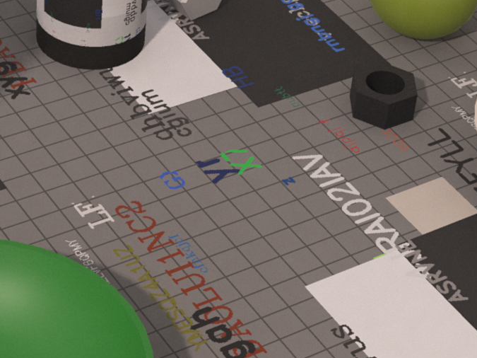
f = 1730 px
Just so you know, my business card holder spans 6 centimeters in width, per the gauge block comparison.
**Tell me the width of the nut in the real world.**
That'd be about 3.5 centimeters.

